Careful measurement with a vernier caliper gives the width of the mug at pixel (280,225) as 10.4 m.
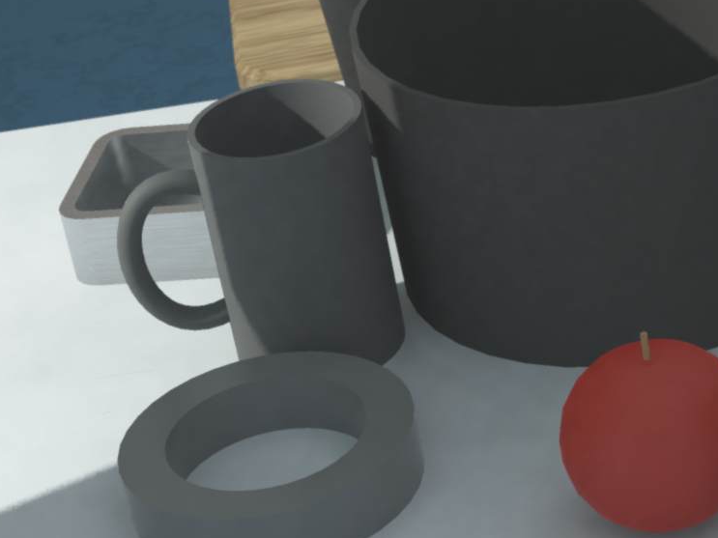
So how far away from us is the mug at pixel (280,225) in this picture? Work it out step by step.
10.4 m can't be right, so I'll go by the picture.
Actual size ≈ 10.4 cm
Edges: (120, 263), (382, 213)
Size in the image = √((382 − 120)² + (263 − 213)²) = 267 px
Focal length ≈ 2750 px
Depth = focal length × actual size / size in the image = 2750 × 10.4 / 267 = 107.1 cm
